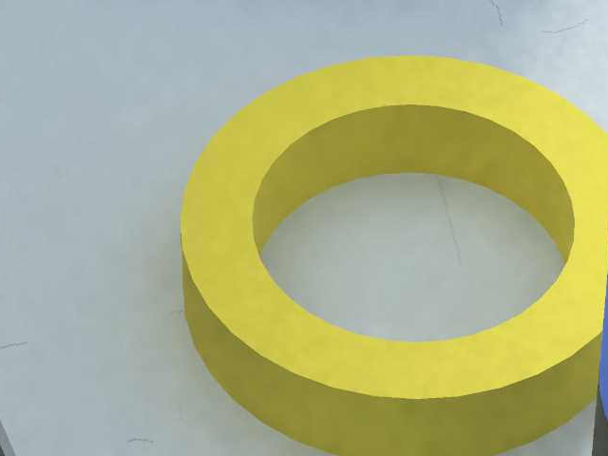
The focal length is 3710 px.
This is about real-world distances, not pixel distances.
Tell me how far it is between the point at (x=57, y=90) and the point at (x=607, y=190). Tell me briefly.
148 millimetres

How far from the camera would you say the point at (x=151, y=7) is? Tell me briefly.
The camera is 956 millimetres from the point at (x=151, y=7).

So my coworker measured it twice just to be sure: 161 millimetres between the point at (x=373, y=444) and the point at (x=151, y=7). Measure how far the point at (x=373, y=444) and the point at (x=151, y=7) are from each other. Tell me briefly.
From what you told me, 161 millimetres.

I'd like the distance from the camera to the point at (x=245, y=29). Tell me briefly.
The camera is 952 millimetres from the point at (x=245, y=29).

